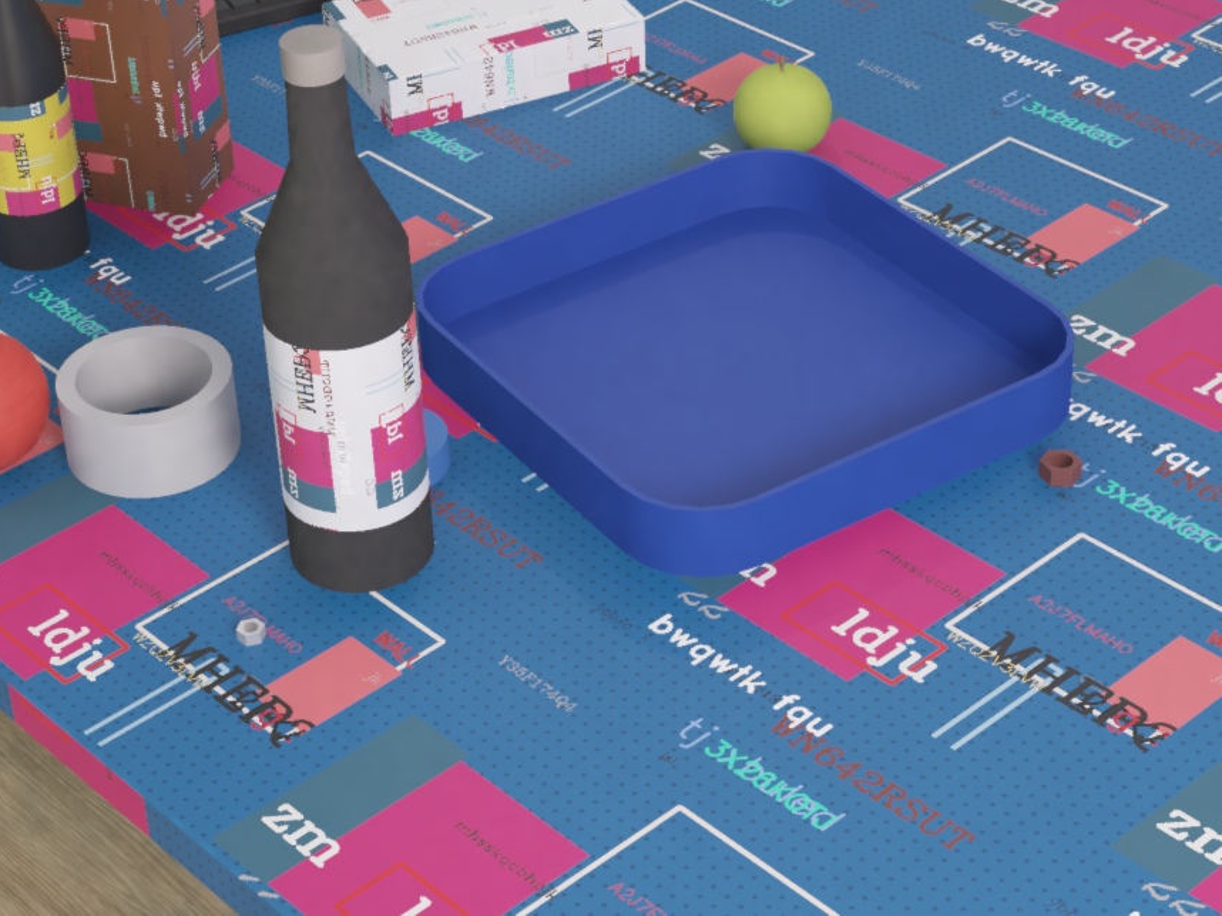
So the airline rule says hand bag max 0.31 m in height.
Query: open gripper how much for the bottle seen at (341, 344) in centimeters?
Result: 7
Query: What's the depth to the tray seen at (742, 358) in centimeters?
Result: 163
